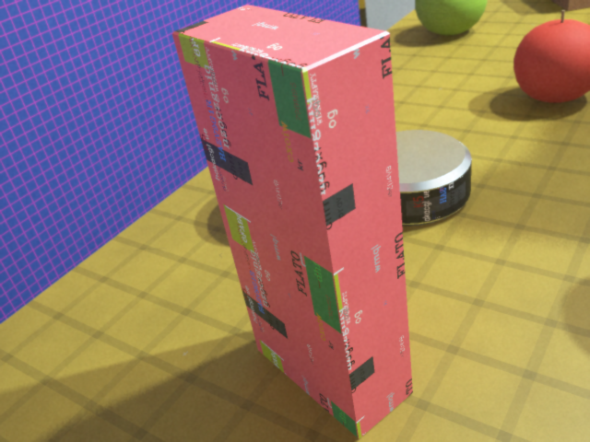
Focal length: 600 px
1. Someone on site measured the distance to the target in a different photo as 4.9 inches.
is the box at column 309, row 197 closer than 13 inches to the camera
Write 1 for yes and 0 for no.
1
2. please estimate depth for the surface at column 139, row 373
Somewhere near 13 inches.
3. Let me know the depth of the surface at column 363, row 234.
Approximately 9 inches.
